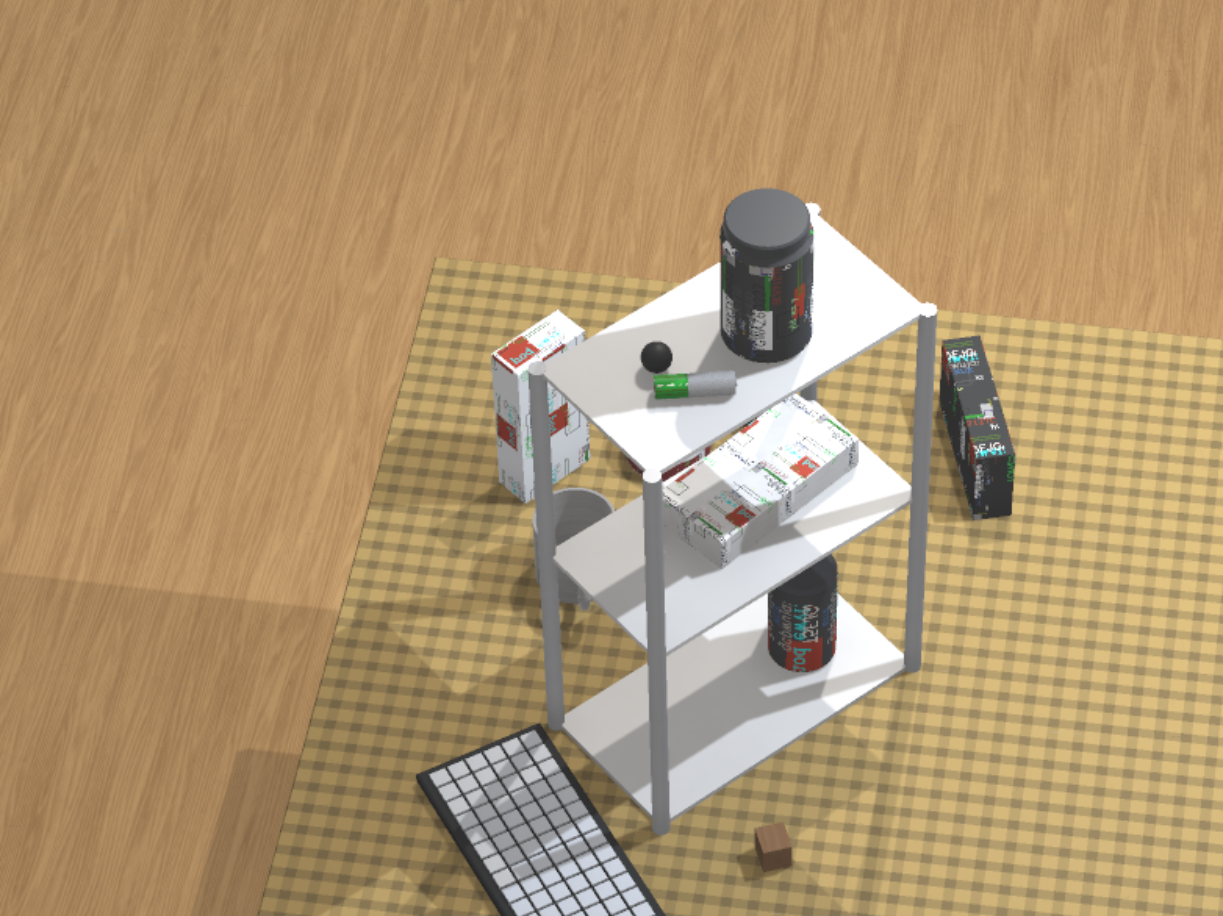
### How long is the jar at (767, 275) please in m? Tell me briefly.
Roughly 0.16 meters.

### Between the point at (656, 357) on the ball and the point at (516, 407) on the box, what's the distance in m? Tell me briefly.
Straight line: 0.5 meters.

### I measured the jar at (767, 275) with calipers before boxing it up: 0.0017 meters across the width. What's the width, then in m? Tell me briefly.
It looks closer to 0.08 meters, so I'd double-check that 0.0017 meters.

